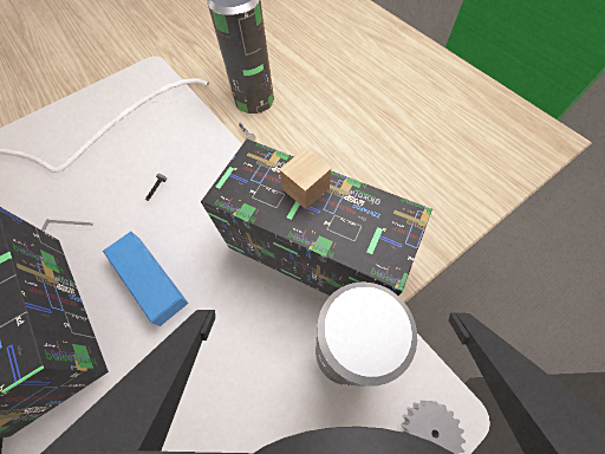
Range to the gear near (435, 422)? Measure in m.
0.246 m.
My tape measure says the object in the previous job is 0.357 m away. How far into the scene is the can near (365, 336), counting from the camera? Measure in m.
0.164 m.
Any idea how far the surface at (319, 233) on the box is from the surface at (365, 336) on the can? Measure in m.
0.089 m.
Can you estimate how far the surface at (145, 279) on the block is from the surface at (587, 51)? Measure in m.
1.726 m.
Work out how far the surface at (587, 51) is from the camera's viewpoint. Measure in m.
1.23 m.
